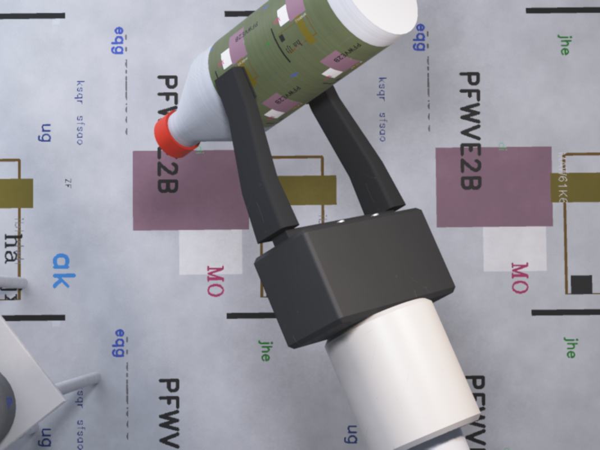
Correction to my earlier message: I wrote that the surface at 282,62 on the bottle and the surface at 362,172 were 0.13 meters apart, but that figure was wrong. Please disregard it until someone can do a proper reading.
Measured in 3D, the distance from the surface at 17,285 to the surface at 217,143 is 0.22 meters.
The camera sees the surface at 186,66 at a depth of 1.3 meters.
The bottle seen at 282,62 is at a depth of 0.87 meters.
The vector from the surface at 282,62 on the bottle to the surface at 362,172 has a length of 0.1 meters.
